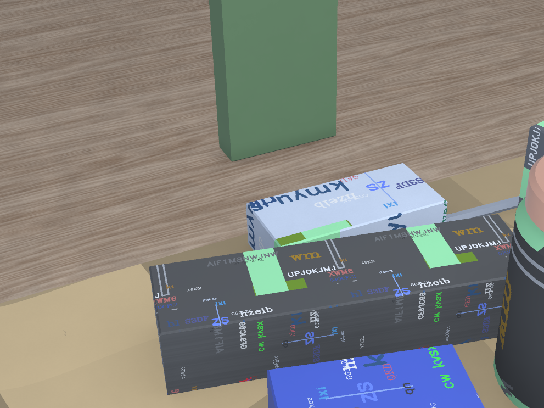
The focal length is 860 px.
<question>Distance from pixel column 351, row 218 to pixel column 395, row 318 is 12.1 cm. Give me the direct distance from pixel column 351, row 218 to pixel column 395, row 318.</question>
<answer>12.1 cm.</answer>
